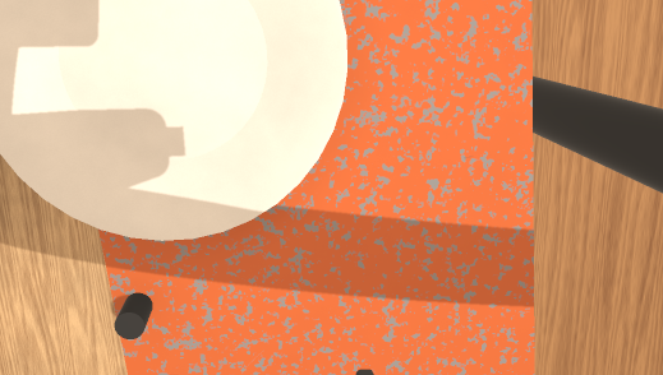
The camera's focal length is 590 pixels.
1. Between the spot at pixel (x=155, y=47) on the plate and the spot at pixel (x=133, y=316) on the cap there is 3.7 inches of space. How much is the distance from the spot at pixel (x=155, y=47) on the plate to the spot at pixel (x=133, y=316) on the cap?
3.7 inches
